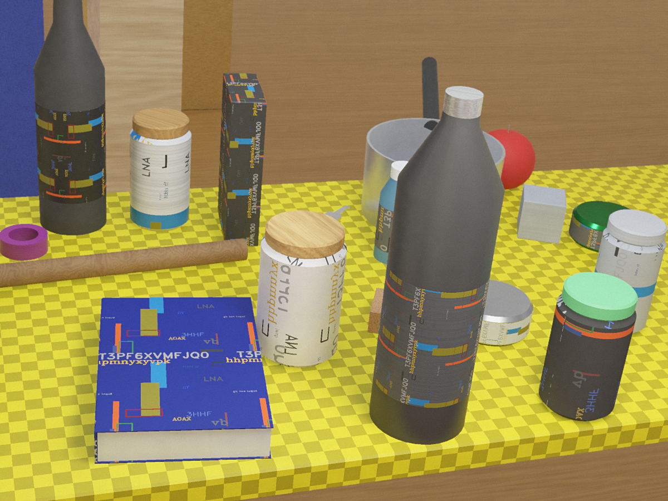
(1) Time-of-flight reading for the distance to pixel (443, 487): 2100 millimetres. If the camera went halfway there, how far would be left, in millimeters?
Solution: That would be 1050 millimetres.
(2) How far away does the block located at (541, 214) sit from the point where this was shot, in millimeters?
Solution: The depth is 1356 millimetres.
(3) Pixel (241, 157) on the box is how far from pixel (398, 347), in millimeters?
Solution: Straight line: 376 millimetres.
